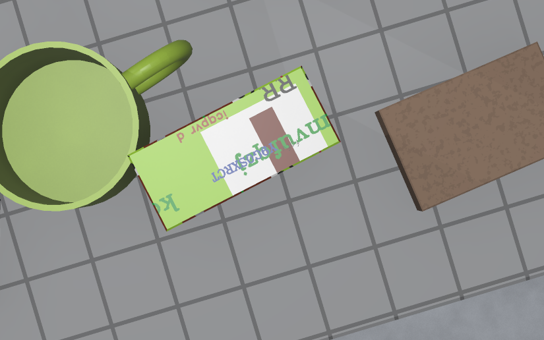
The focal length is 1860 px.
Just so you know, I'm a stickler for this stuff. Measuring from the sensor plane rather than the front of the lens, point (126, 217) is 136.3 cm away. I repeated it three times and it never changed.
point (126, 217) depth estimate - 136.3 cm.
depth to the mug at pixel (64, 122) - 135.7 cm.
